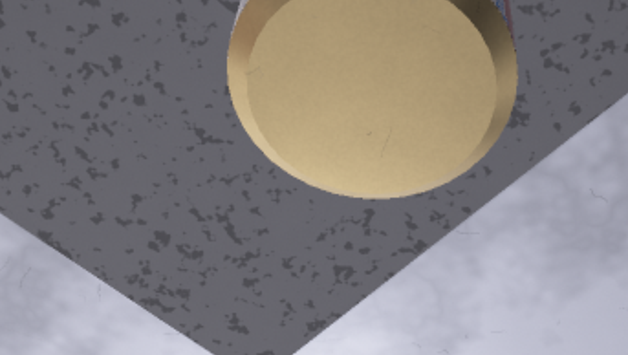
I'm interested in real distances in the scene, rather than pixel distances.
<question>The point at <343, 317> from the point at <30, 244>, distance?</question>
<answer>About 11.1 centimetres, straight-line.</answer>
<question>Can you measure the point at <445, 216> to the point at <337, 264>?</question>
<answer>My estimate is 4.3 centimetres.</answer>
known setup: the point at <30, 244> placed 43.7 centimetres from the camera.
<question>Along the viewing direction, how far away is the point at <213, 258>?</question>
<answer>43.1 centimetres.</answer>
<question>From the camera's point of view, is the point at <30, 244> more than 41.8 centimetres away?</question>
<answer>yes</answer>
